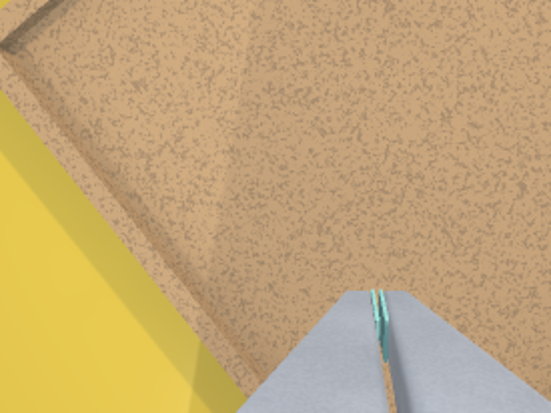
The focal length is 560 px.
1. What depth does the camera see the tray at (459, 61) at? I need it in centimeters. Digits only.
17.4
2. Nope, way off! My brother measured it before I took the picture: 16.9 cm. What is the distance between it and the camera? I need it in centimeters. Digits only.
16.9
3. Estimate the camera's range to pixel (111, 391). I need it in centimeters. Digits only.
21.6
